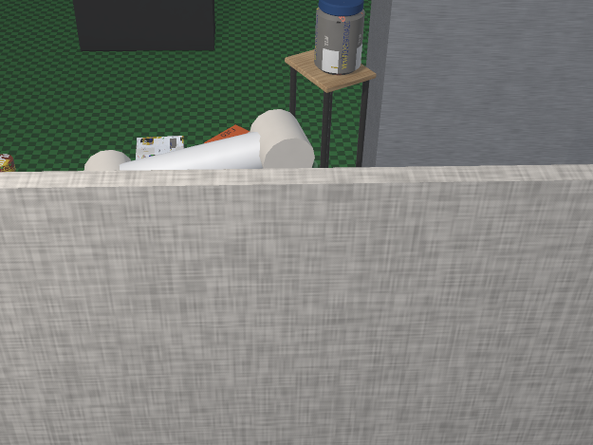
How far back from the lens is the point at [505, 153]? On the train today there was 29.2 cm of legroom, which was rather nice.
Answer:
233.7 cm
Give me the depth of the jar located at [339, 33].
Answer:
105.8 cm
